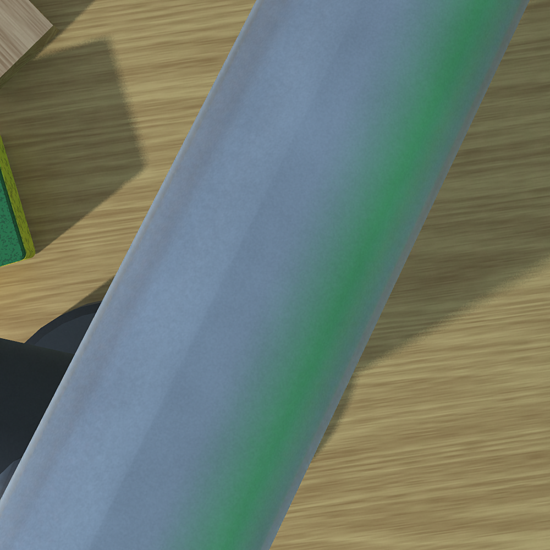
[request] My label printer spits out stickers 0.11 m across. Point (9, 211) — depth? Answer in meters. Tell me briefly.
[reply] Approximately 0.784 m.
